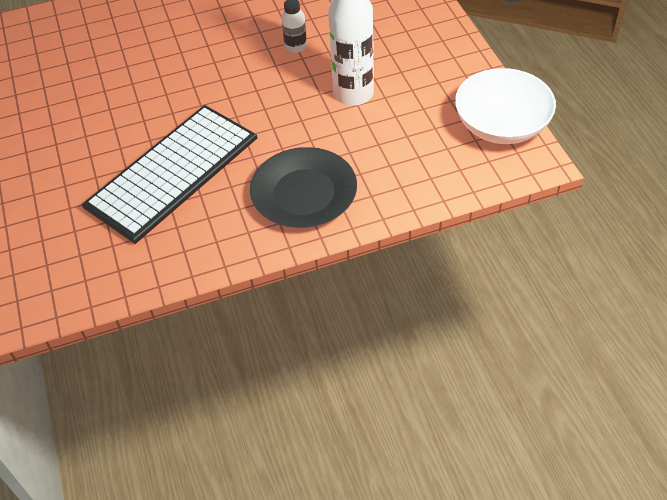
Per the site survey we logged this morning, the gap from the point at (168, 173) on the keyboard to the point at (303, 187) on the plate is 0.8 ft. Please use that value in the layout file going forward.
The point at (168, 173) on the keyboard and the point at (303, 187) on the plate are 0.8 ft apart.
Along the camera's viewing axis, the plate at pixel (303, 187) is 5.1 ft out.
